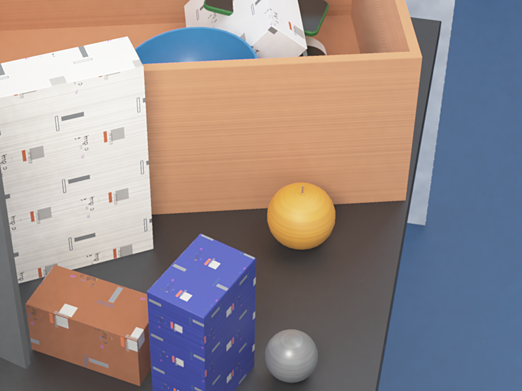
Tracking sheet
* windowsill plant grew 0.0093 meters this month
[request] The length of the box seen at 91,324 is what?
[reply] It comes to about 0.14 meters.
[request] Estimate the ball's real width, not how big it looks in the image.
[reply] The ball: about 0.06 meters.
